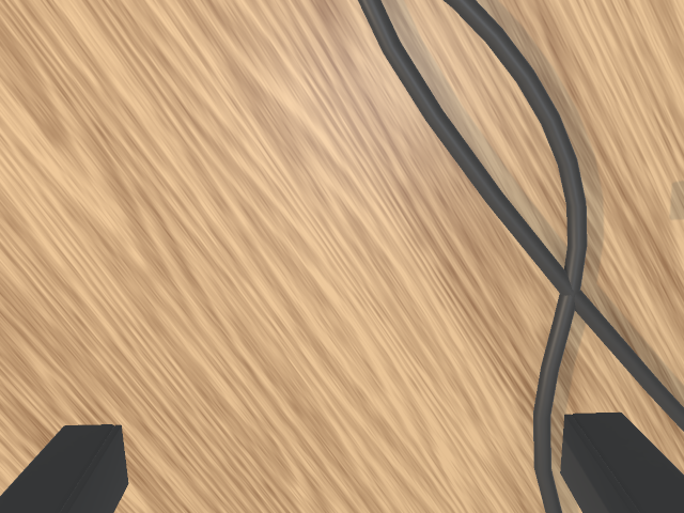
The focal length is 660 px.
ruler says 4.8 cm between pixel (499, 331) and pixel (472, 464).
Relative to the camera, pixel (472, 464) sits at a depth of 21.8 cm.
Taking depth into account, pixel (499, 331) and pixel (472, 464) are 4.8 cm apart.
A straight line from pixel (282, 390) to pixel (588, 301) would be 9.7 cm long.
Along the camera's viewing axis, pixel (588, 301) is 19.7 cm out.
